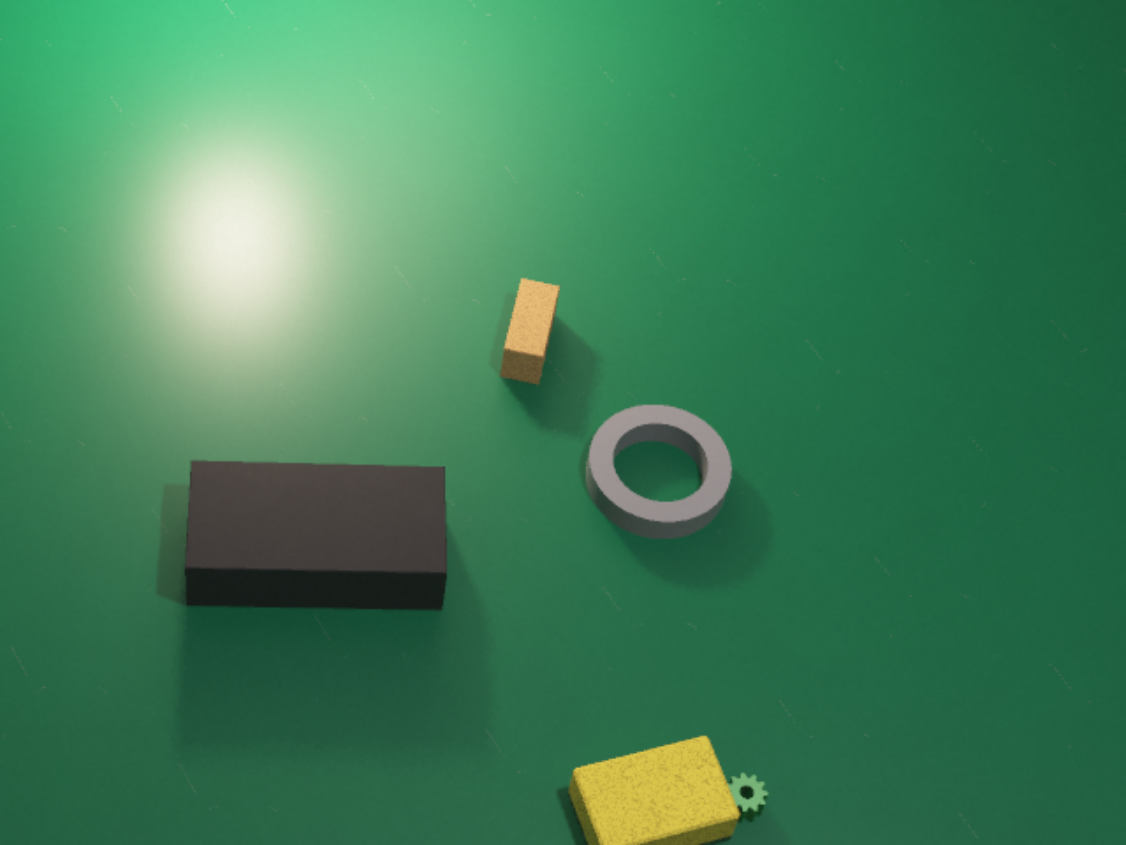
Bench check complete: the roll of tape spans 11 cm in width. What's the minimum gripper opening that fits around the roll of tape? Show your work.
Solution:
Physical size = 11.0 cm (given)
No estimate is needed, so the answer is 11.0 cm.
